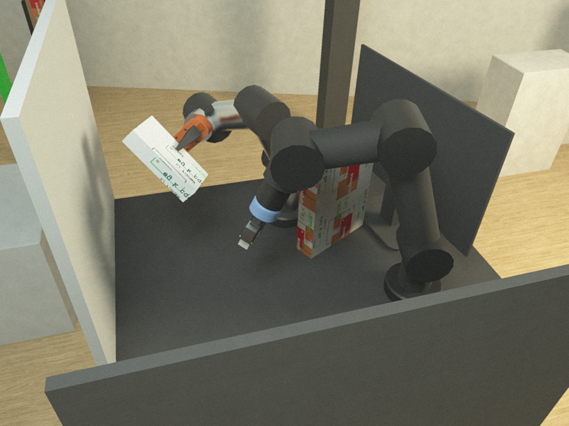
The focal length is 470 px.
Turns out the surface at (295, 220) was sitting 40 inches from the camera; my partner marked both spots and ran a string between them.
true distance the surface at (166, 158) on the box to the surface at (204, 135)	4.3 inches
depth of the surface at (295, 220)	40 inches
